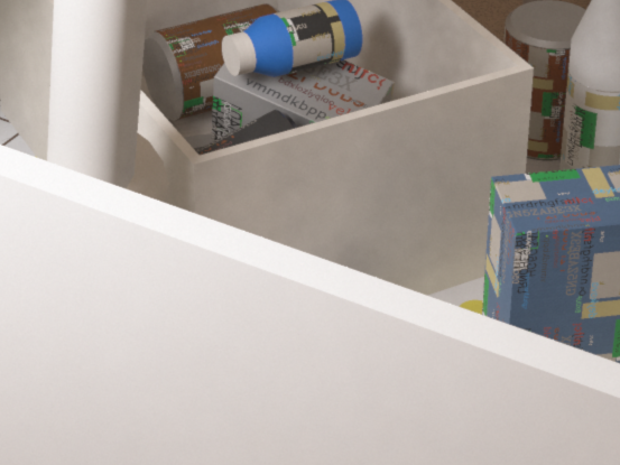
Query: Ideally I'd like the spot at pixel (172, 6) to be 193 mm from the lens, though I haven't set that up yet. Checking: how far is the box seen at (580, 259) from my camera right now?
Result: approximately 1242 mm
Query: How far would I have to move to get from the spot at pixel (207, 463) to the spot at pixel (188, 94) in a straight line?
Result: approximately 676 mm
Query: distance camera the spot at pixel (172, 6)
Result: approximately 1661 mm
